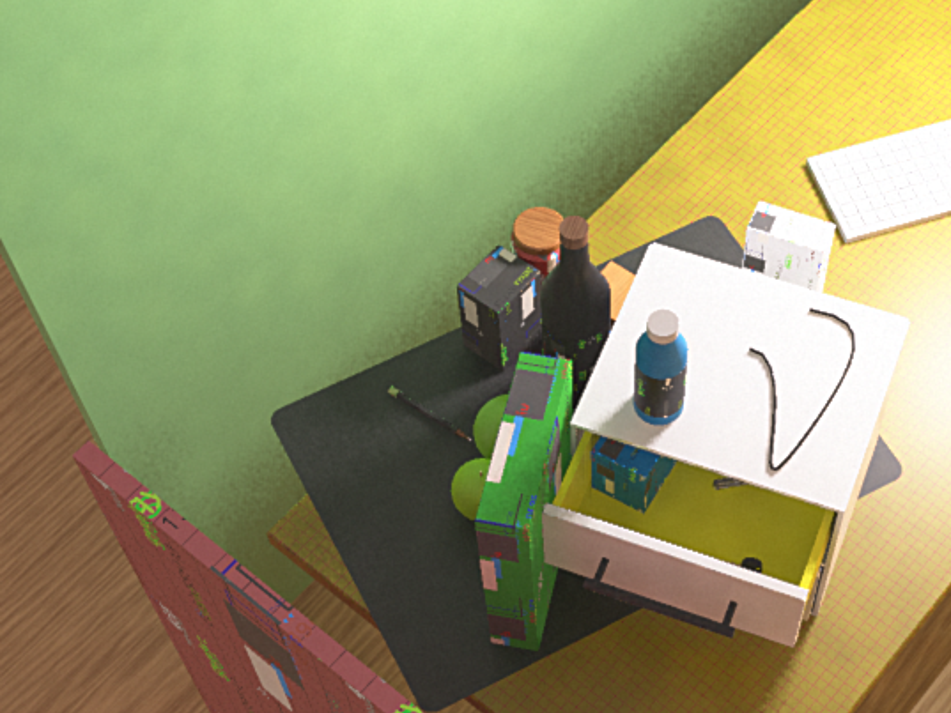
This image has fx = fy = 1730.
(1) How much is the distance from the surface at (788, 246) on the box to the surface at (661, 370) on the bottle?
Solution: 0.38 metres
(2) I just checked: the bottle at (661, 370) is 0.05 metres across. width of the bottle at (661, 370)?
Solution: 0.05 metres
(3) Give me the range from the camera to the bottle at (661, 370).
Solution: 1.67 metres
